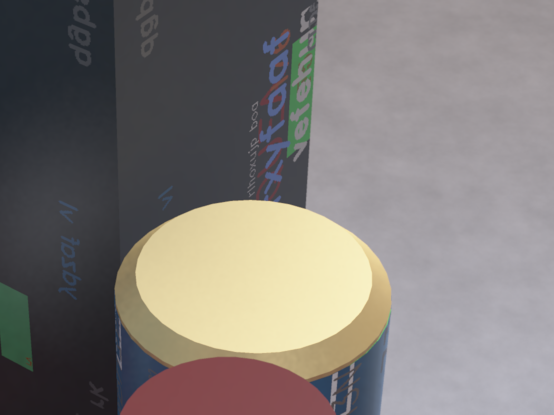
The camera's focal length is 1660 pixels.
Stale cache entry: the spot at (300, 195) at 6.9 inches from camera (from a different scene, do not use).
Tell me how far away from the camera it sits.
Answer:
Approx. 16.1 inches.
